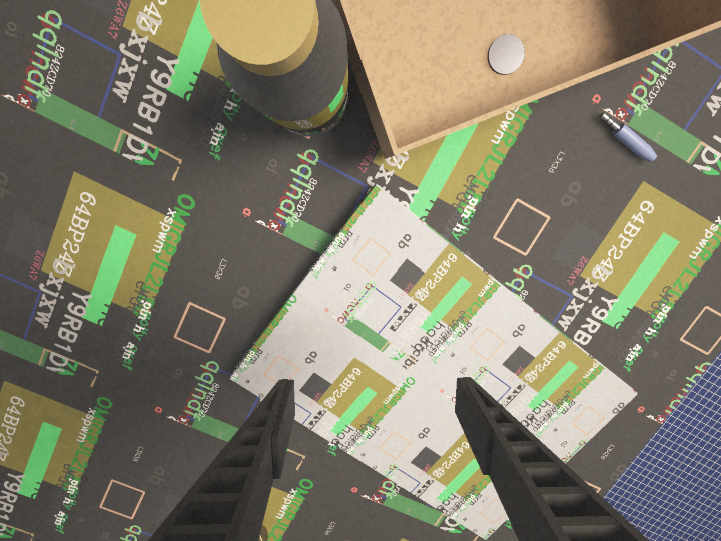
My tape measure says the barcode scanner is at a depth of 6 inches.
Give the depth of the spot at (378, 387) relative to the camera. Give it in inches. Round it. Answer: 10 inches or so.
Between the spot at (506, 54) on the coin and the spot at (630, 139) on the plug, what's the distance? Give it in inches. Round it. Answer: I get 4 inches.
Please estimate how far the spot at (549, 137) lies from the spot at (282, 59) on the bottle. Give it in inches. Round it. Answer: About 7 inches apart.
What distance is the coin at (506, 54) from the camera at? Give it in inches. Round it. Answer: The coin at (506, 54) sits about 9 inches away.
